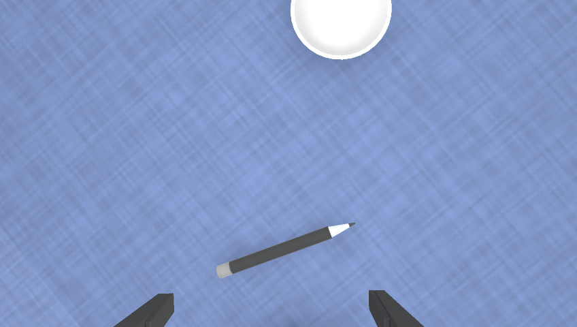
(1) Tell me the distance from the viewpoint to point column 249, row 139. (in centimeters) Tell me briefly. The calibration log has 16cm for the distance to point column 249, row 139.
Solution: Depth: 16 cm.
